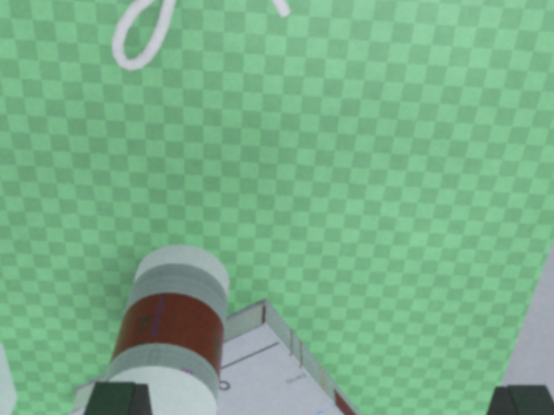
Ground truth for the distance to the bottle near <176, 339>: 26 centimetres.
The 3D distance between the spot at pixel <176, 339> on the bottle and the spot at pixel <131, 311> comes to 3 centimetres.
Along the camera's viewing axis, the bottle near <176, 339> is 26 centimetres out.
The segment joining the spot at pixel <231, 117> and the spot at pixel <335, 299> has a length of 12 centimetres.
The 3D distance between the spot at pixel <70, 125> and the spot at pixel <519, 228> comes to 21 centimetres.
